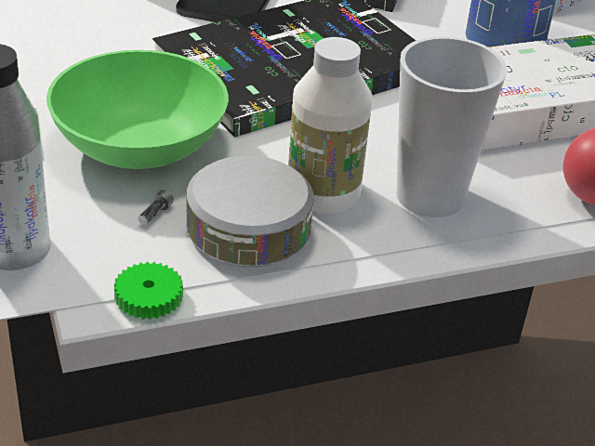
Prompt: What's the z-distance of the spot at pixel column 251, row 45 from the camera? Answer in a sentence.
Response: The camera is 92.4 centimeters from the spot at pixel column 251, row 45.

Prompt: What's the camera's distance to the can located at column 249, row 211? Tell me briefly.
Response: Depth: 72.2 centimeters.

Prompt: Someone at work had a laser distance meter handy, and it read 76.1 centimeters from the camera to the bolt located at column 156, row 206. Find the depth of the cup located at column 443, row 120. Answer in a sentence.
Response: The depth is 72.5 centimeters.

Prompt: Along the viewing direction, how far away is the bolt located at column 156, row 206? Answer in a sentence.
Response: No need to estimate: it's 76.1 centimeters.

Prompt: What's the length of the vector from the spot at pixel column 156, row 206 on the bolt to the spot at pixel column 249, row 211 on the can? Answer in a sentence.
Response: I get 7.6 centimeters.

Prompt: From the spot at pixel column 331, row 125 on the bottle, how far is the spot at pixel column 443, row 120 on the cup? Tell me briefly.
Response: 7.4 centimeters

